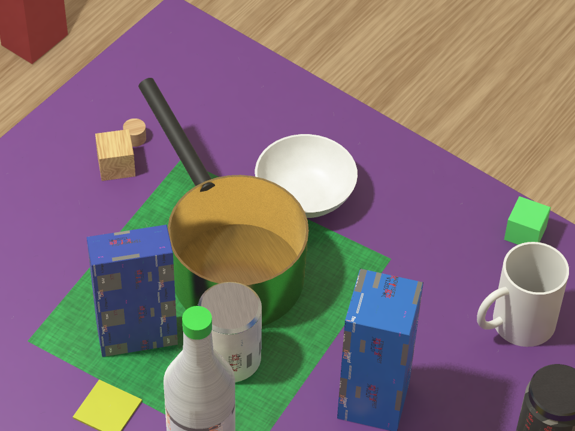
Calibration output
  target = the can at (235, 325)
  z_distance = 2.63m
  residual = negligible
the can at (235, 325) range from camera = 2.63m
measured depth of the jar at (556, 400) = 2.56m
